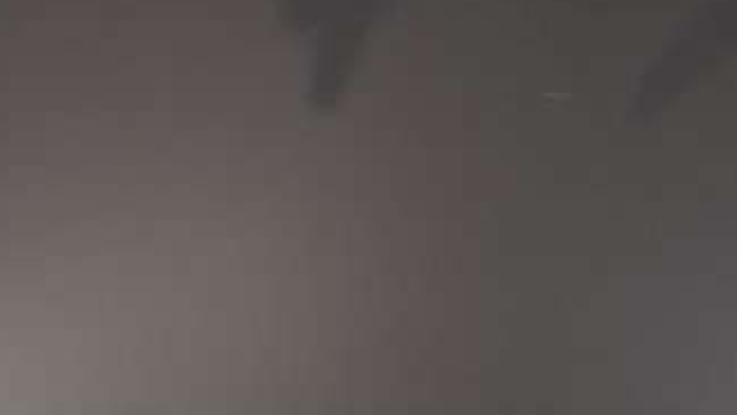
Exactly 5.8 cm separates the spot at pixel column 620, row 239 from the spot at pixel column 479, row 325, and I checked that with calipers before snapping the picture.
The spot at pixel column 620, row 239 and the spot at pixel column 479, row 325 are 5.8 cm apart.
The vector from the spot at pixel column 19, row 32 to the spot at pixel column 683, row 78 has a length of 20.8 cm.
